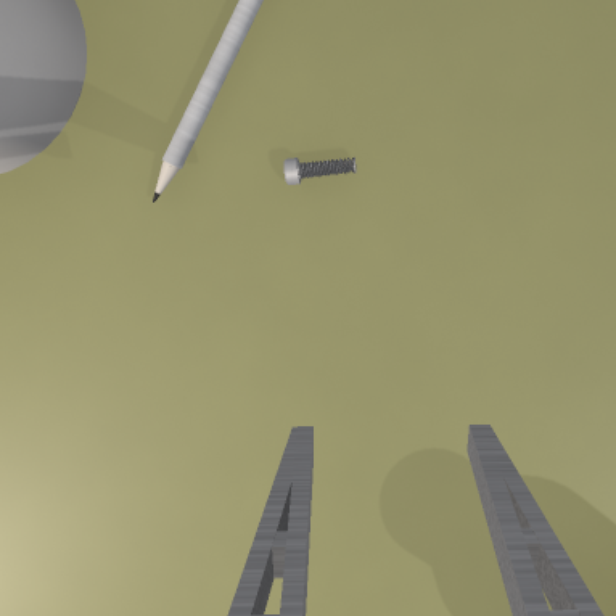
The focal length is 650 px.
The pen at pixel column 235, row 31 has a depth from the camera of 0.226 m.
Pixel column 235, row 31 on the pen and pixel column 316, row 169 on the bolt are 0.056 m apart.
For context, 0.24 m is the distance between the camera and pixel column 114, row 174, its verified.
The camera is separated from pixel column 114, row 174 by 0.24 m.
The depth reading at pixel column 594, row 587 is 0.23 m.
